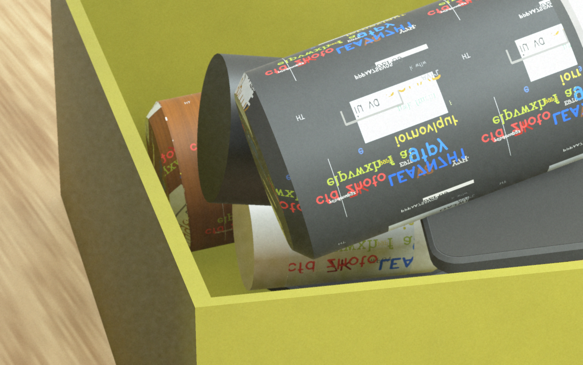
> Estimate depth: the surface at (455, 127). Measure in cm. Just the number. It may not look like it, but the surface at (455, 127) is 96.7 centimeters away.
96.7
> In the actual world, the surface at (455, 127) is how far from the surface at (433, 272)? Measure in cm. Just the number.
22.4
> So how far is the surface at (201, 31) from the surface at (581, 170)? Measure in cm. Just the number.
33.8
